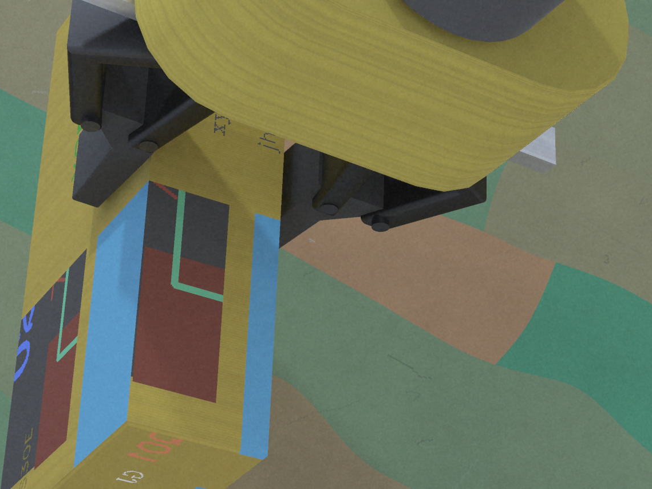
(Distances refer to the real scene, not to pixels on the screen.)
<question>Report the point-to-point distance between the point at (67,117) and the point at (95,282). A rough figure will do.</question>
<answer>8 centimeters</answer>
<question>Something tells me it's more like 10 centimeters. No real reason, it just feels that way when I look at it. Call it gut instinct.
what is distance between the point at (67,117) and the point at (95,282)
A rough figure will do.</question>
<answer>8 centimeters</answer>
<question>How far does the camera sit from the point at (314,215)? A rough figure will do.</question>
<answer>52 centimeters</answer>
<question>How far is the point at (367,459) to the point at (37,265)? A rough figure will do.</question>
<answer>14 centimeters</answer>
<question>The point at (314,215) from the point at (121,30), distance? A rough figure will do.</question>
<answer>8 centimeters</answer>
